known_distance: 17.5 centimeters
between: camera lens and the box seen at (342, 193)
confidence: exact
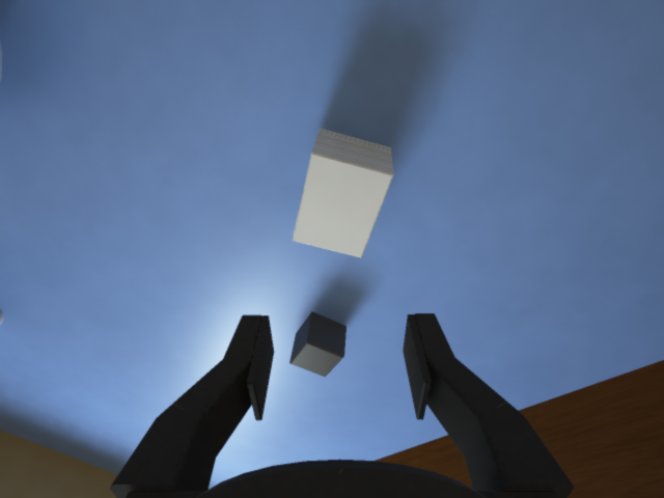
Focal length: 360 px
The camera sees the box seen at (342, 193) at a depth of 17.5 centimeters.
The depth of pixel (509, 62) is 16.6 centimeters.
